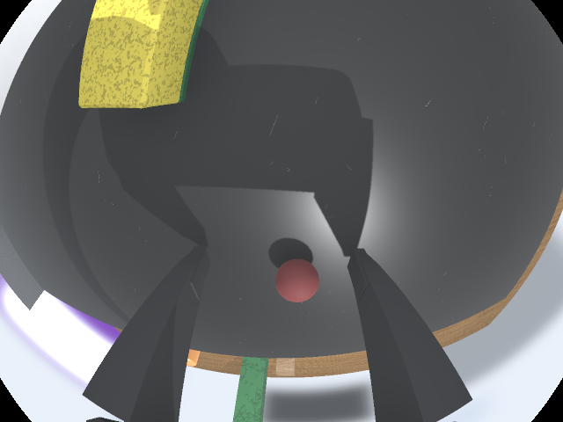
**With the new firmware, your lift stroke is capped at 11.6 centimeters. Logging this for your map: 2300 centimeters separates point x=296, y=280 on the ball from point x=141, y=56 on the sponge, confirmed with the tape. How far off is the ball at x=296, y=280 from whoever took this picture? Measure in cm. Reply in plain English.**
Roughly 13.2 centimeters from the viewpoint.

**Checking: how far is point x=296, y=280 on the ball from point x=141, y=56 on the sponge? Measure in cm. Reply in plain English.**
Roughly 15.4 centimeters. The 2300 centimeters figure must have the wrong number or unit.

